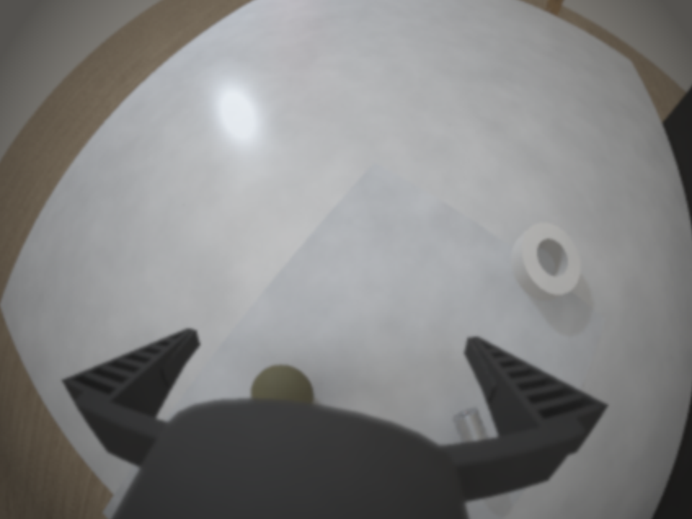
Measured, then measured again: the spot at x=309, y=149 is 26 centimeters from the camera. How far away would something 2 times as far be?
That comes to 52 centimeters.
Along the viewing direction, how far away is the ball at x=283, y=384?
15.4 centimeters.
